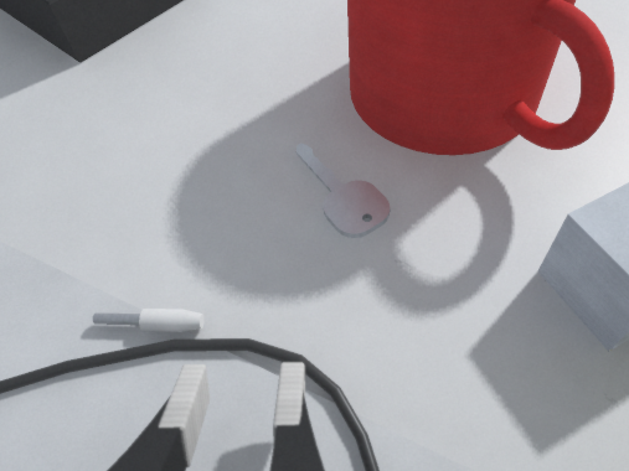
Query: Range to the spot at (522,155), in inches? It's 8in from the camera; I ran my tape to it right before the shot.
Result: 8in
